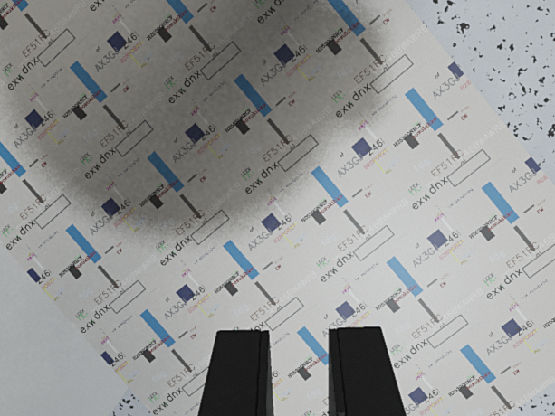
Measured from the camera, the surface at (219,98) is 0.27 metres away.
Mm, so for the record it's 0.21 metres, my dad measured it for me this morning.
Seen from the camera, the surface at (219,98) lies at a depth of 0.21 metres.
